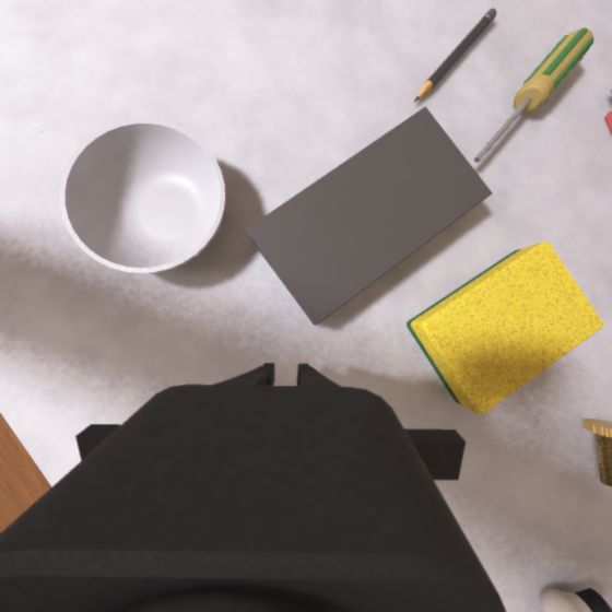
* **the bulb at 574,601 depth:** 15.3 cm
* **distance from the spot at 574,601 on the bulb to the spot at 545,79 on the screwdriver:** 37.6 cm
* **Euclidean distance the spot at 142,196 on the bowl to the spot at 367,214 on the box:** 16.5 cm
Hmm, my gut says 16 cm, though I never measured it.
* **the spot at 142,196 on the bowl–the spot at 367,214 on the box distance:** 16.5 cm
